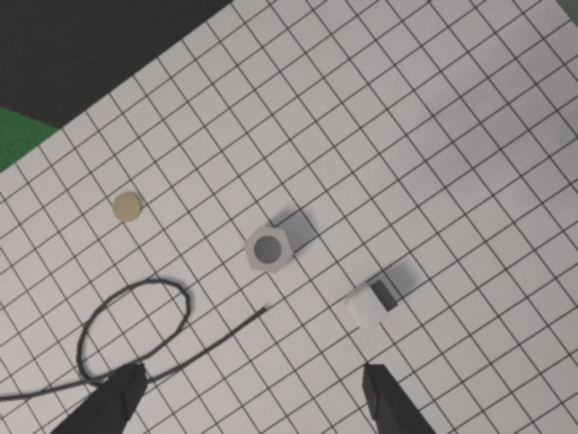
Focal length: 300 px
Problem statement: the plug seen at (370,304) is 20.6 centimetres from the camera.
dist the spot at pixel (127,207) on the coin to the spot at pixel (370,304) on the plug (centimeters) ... 20.1
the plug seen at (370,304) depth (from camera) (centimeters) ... 20.6
